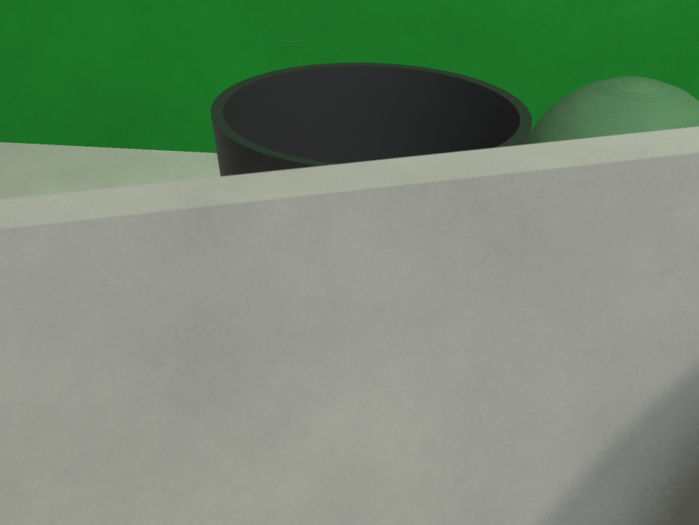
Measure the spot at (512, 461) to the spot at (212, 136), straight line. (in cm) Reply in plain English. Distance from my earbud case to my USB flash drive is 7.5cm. That's roughly 46.5cm.
